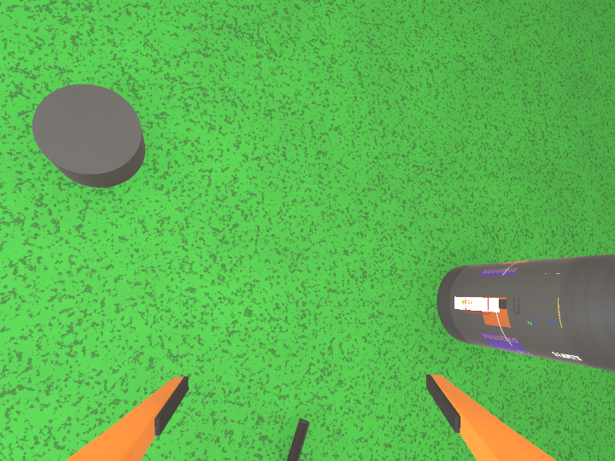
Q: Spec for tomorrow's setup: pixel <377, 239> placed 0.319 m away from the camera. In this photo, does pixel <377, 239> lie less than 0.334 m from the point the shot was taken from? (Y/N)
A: Y.
